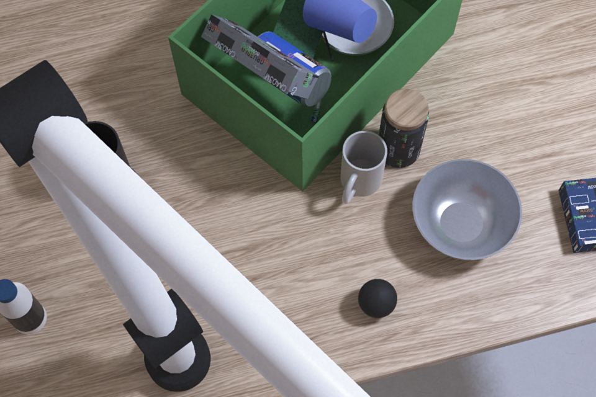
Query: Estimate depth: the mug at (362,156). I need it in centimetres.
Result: 151 centimeters
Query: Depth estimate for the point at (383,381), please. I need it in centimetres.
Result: 229 centimeters
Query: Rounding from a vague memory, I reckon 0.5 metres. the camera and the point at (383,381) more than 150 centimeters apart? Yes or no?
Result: yes
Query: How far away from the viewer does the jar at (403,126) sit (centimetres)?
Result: 139 centimeters
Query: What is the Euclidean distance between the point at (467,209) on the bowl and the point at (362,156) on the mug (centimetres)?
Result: 18 centimeters
